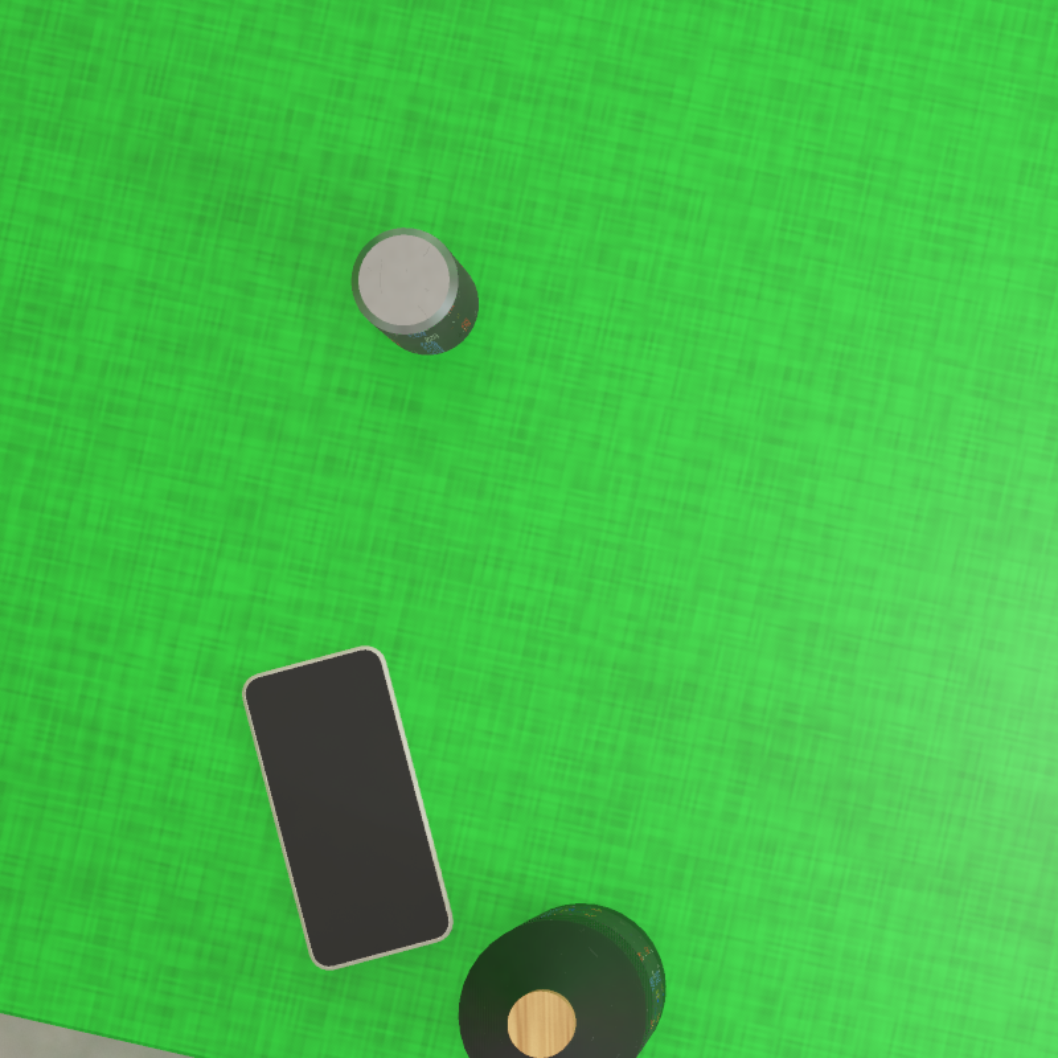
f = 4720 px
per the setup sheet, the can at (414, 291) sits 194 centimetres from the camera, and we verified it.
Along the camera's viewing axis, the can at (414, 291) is 194 centimetres out.
